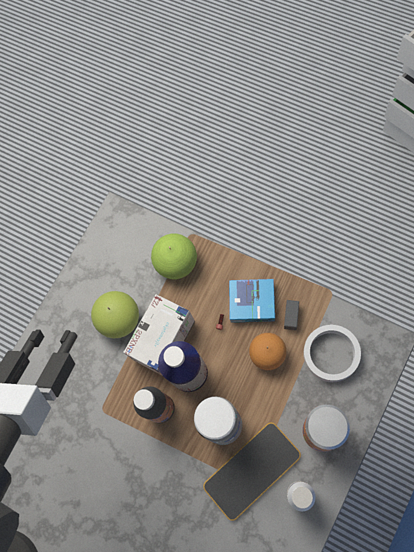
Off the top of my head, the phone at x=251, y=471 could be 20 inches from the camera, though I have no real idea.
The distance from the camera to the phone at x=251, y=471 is 40 inches.
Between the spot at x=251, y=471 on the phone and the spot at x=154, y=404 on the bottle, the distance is 8 inches.
